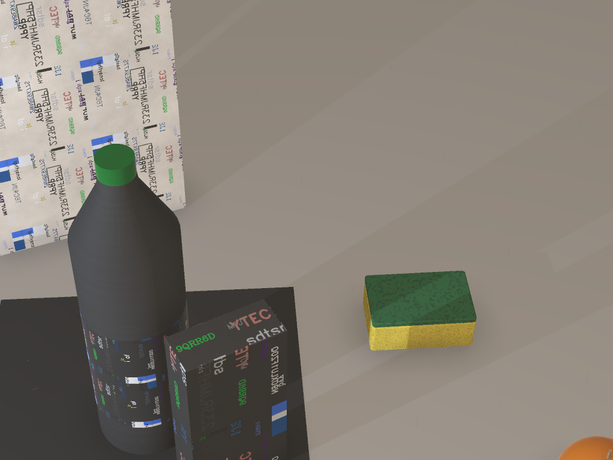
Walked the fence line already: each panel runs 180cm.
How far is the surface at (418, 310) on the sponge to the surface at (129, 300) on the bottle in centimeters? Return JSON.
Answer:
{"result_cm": 33}
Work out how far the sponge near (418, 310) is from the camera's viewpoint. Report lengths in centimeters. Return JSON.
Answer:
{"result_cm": 110}
